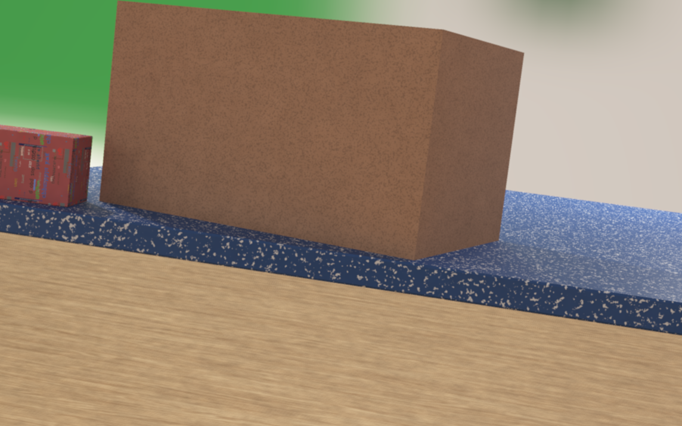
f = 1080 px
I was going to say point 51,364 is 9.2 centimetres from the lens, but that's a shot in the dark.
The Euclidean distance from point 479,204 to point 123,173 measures 39.1 centimetres.
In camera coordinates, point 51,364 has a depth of 337.4 centimetres.
